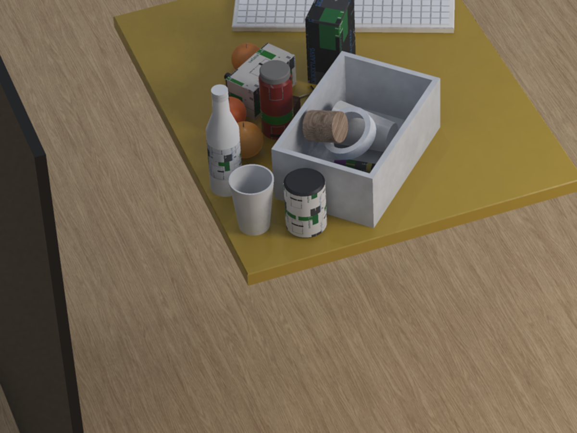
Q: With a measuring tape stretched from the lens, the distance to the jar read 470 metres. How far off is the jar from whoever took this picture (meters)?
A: That 470 metres doesn't fit this picture. I'd estimate 4.89 metres.
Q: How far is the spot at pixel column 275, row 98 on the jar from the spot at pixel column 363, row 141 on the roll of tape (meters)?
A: 0.2 metres
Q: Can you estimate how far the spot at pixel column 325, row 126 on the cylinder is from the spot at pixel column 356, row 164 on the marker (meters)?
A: 0.12 metres
